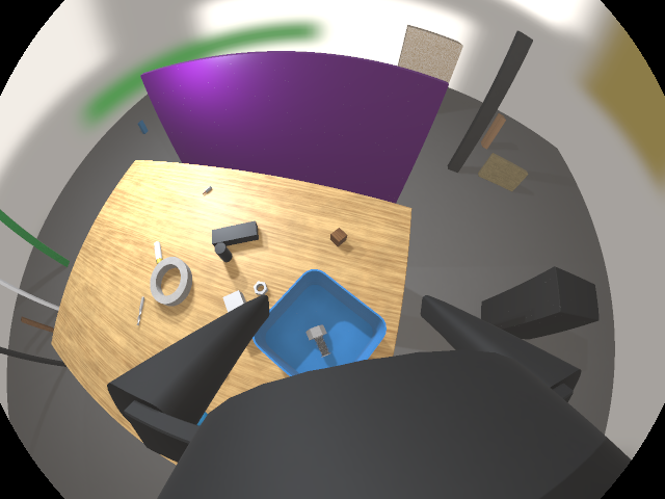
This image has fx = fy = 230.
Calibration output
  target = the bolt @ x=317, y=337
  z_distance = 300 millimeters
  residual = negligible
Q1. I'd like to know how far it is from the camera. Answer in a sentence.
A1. You said it's 300 millimeters.

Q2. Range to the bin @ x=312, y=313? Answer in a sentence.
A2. That's 333 millimeters.

